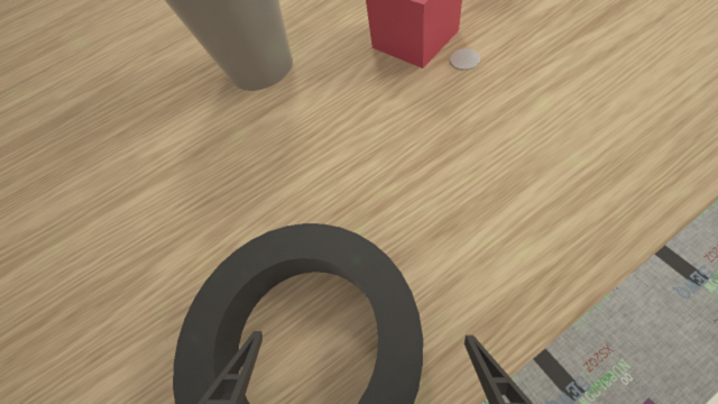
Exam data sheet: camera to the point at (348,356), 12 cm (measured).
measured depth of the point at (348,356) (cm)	12
